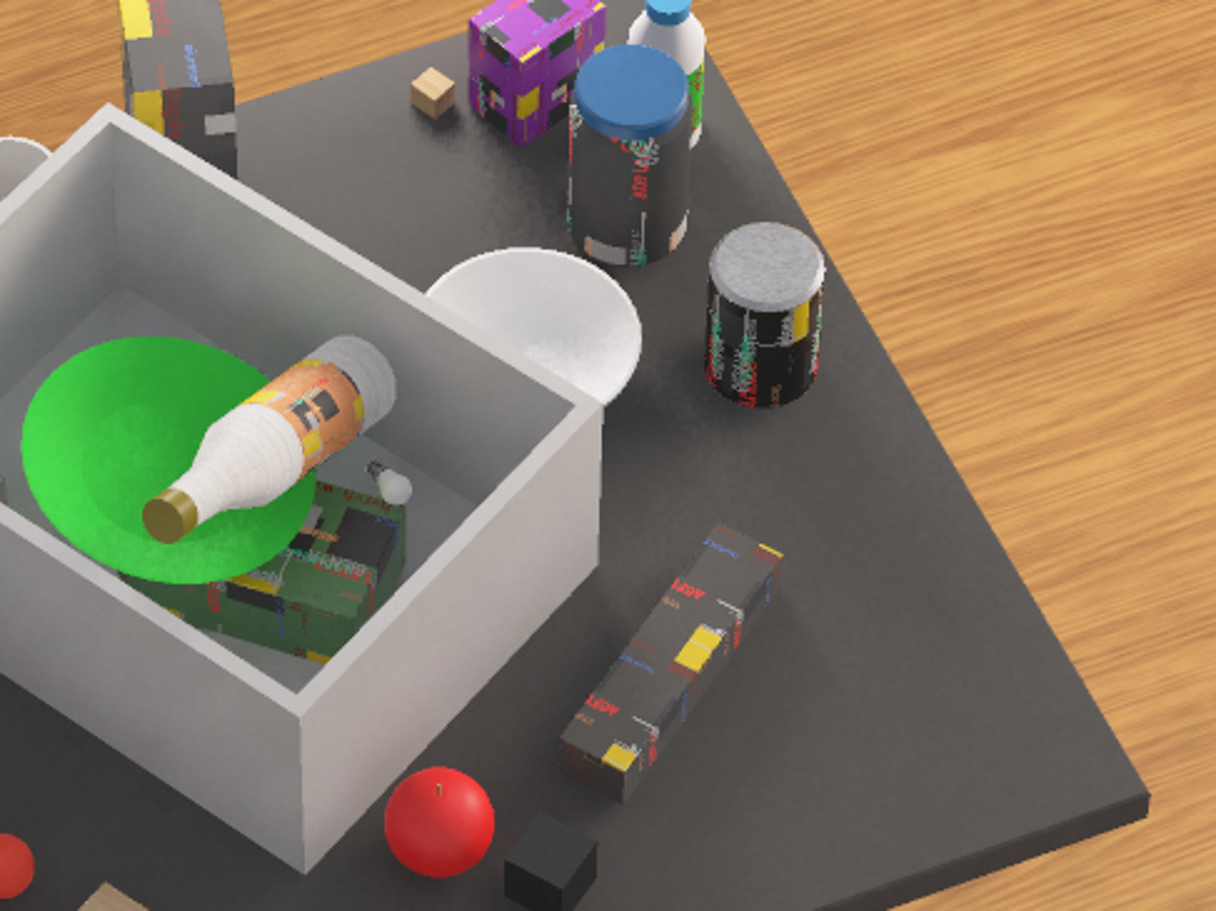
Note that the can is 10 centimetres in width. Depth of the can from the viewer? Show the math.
True size ≈ 10.0 cm (given)
Endpoints: (706, 312), (819, 318)
Apparent size = √((819 − 706)² + (318 − 312)²) = 113 px
Focal length ≈ 5910 px
Distance from the camera = focal length × true size ÷ apparent size = 5910 × 10.0 ÷ 113 = 523.0 cm
